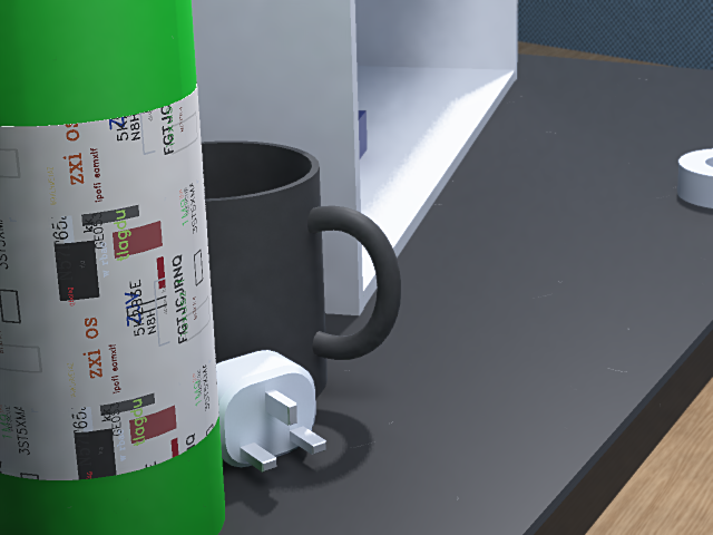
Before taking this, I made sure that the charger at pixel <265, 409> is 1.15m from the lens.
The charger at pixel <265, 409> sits 1.15m from the camera.
